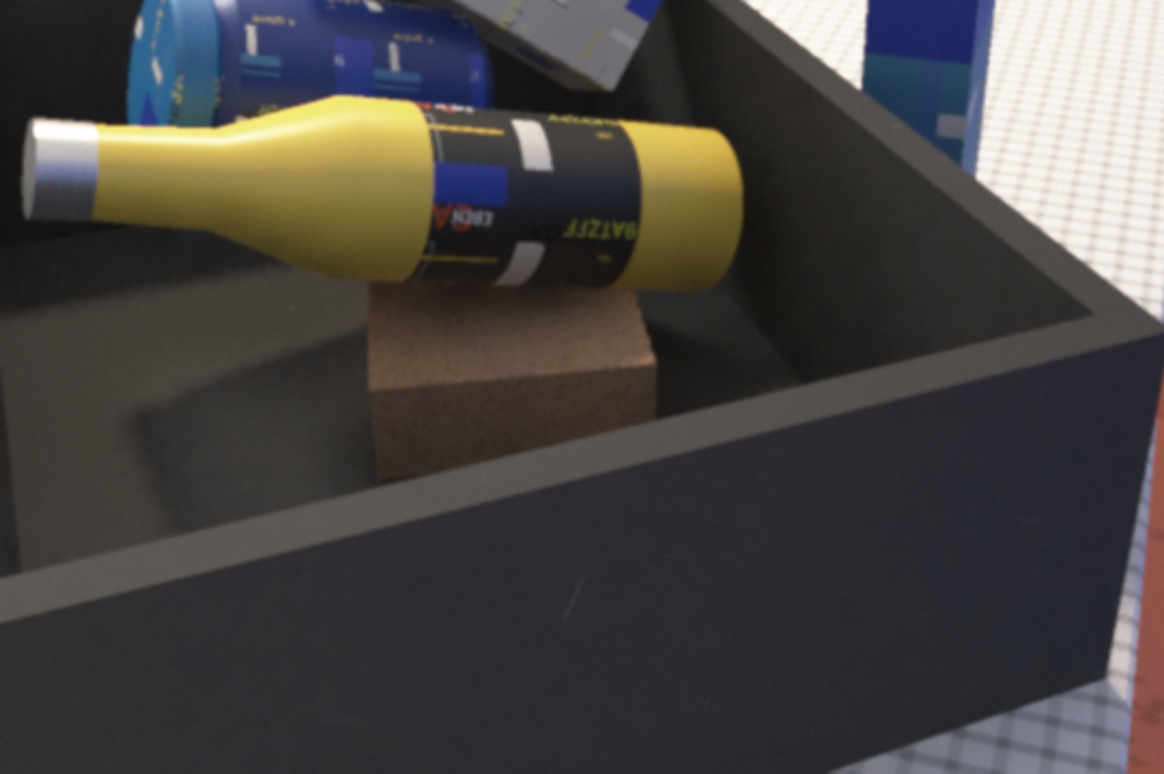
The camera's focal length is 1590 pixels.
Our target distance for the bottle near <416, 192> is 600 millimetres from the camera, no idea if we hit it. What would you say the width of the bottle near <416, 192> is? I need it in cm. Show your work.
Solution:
Depth ~ 51.4 cm
Opposite edges: (378, 280), (387, 102)
Size in pixels = sqrt((387 - 378)**2 + (280 - 102)**2) = 178 px
Actual size = depth * size in pixels / focal length = 51.4 * 178 / 1590 = 5.8 cm
